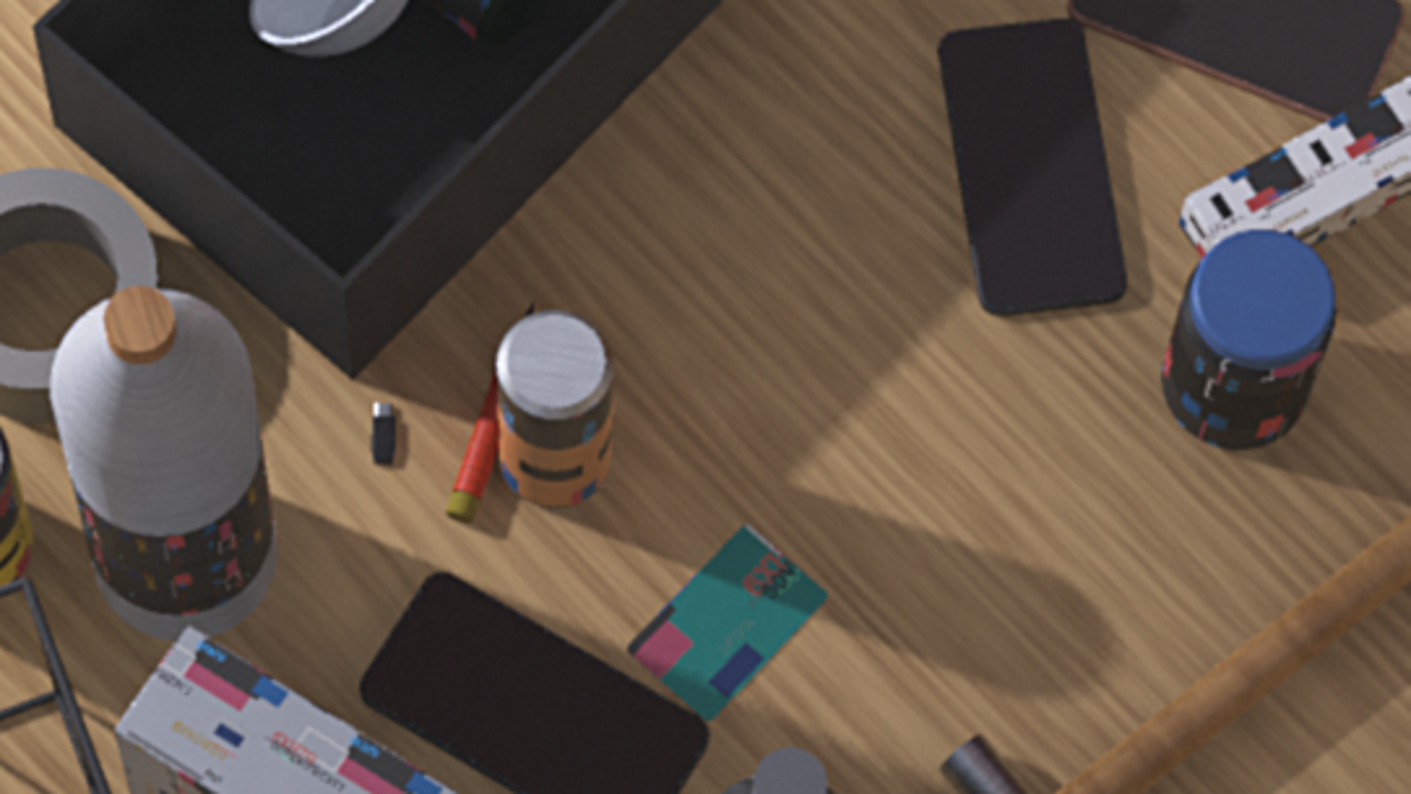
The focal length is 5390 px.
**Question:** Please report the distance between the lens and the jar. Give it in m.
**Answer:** 2.48

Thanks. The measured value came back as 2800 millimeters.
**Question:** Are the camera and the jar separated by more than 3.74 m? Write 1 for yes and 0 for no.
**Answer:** 0

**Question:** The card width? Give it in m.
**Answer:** 0.06

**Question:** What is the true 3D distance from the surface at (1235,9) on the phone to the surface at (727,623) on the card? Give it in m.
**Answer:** 0.46

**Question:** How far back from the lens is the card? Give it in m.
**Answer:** 2.88

